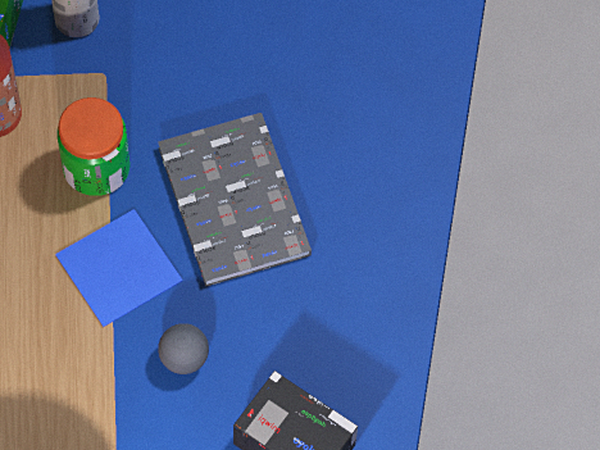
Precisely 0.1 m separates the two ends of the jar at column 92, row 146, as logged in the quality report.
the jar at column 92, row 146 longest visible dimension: 0.1 m
